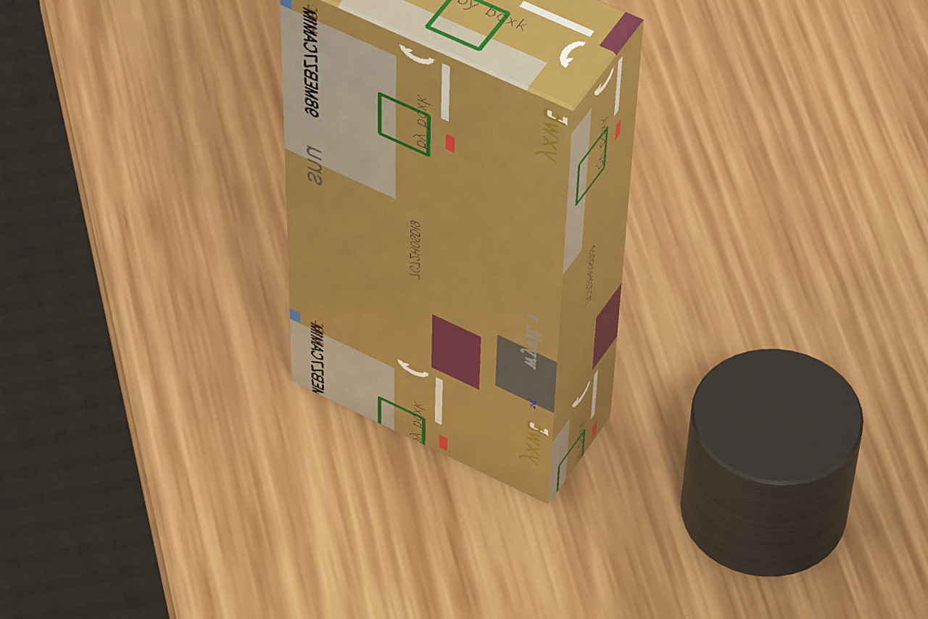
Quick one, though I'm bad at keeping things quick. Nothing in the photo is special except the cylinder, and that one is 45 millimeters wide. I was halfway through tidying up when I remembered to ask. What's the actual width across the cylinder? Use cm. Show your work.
True size = 4.5 cm (given)
There's nothing to calculate: the width is 4.5 cm.
